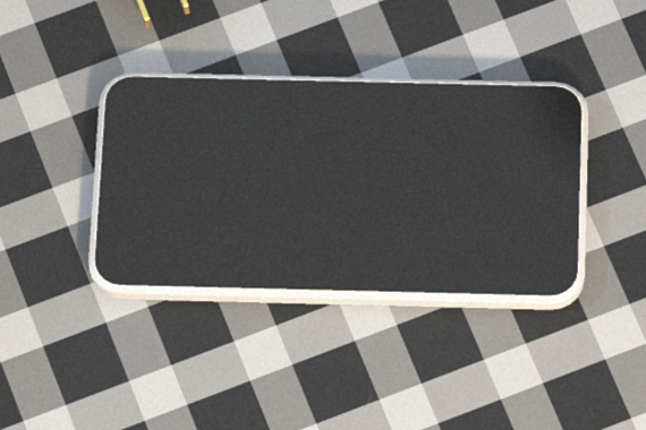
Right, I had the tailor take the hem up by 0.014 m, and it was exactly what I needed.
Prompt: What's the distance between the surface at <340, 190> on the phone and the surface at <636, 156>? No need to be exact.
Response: roughly 0.1 m

